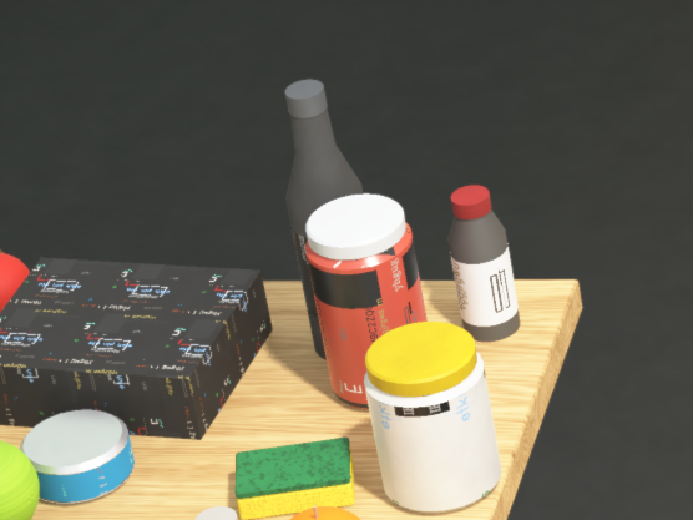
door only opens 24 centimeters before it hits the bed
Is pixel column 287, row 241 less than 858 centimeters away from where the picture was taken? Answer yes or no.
Yes.

